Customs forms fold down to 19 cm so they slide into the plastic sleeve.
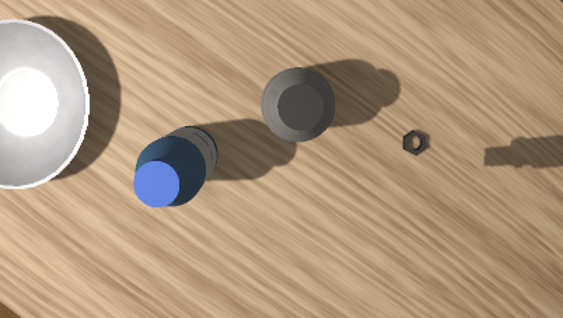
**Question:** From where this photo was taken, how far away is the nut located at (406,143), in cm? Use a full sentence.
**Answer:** The camera sees the nut located at (406,143) at a depth of 51.3 cm.

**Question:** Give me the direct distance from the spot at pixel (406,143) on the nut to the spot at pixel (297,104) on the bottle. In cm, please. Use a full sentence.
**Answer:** The direct distance between the spot at pixel (406,143) on the nut and the spot at pixel (297,104) on the bottle works out to 16.4 cm.

